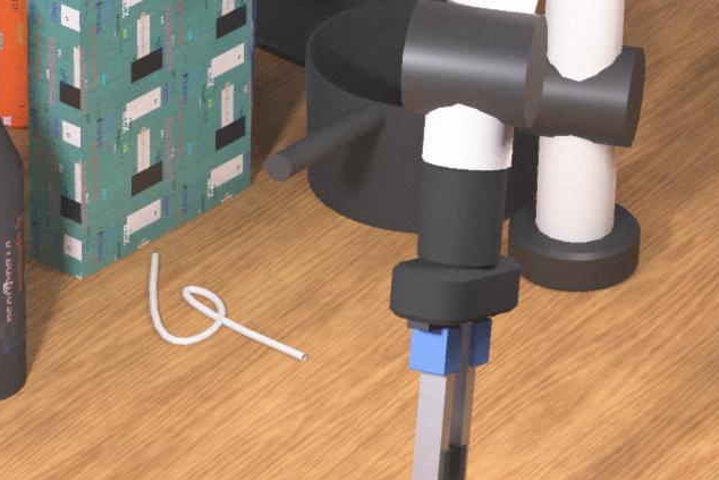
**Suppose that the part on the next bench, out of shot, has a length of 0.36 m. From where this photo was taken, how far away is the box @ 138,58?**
3.88 m

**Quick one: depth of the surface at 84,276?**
3.91 m

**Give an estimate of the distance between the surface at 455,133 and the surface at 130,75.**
0.52 m

